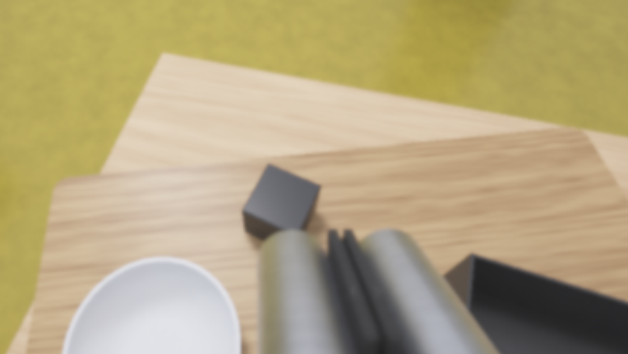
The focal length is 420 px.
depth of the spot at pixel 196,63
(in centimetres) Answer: approximately 51.6 cm
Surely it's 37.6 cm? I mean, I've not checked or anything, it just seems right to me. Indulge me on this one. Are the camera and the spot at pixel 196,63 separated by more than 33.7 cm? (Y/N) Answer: Y
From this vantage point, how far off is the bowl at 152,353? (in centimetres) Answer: approximately 35.5 cm
